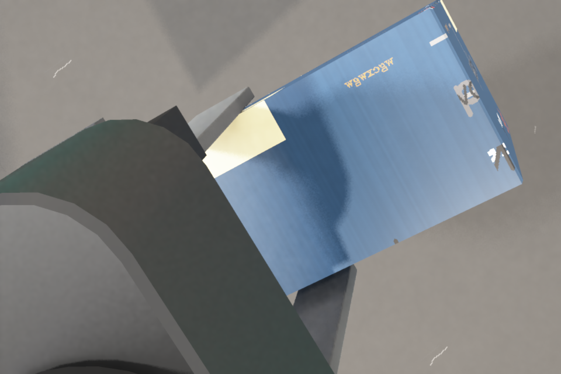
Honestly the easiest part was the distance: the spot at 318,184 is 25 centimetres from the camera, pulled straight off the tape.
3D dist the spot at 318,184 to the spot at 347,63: 3.6 centimetres
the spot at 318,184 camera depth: 25 centimetres
